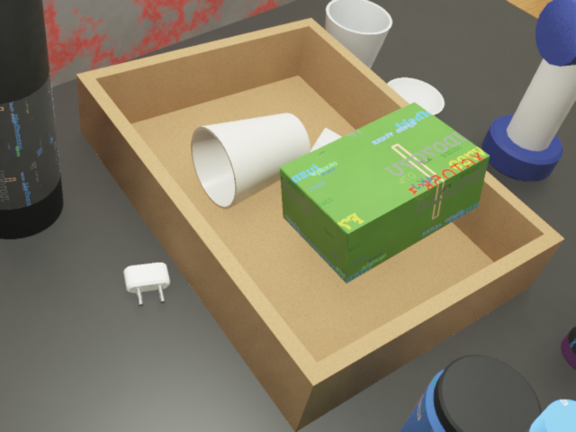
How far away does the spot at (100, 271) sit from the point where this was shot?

About 24.1 inches from the camera.

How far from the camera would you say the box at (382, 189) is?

About 22.8 inches.

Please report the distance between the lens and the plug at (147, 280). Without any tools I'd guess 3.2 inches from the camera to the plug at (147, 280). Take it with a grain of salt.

About 23.5 inches.

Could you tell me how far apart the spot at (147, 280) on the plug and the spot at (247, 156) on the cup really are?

It's about 5.8 inches.

